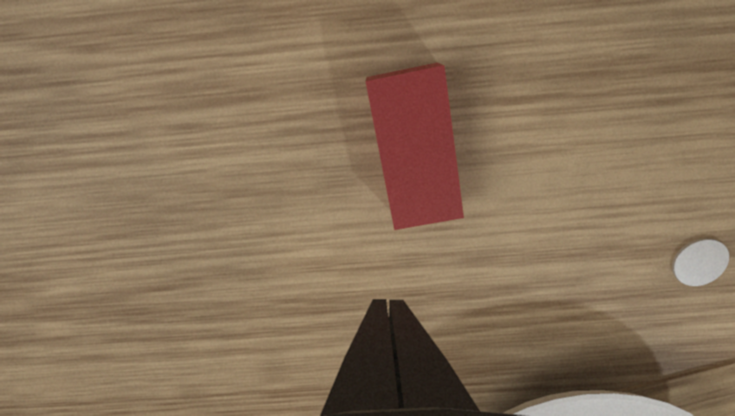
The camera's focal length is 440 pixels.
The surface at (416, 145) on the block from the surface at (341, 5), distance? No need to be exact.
6 cm
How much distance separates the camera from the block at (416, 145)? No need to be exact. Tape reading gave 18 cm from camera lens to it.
18 cm
